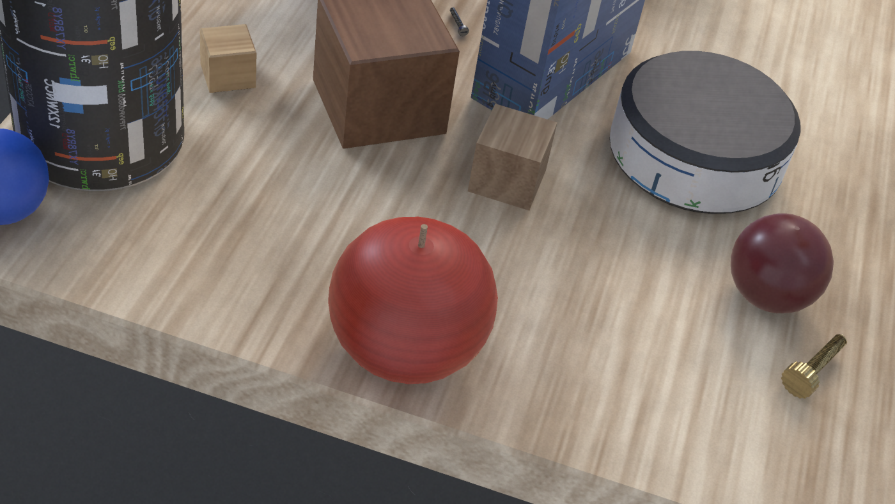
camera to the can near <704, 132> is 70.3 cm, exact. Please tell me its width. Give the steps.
Distance from the camera: about 70.3 cm (as stated)
Endpoints: (618, 103), (789, 160)
Span in the image = sqrt((789 - 618)^2 + (160 - 103)^2) = 180 px
Focal length: about 1330 px
Physical span = distance from the camera * span in the image / focal length = 70.3 * 180 / 1330 = 9.5 cm
